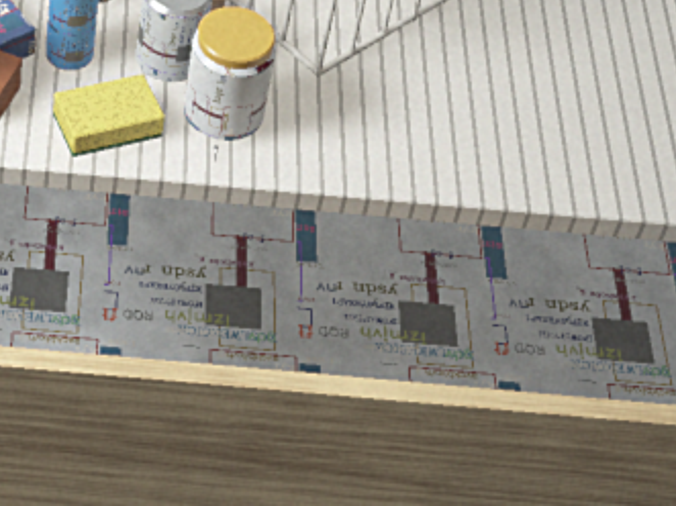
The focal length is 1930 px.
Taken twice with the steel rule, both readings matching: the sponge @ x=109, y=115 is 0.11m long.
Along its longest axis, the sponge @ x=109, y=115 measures 0.11m.
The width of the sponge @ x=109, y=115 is 0.07m.
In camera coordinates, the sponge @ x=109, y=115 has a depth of 2.07m.
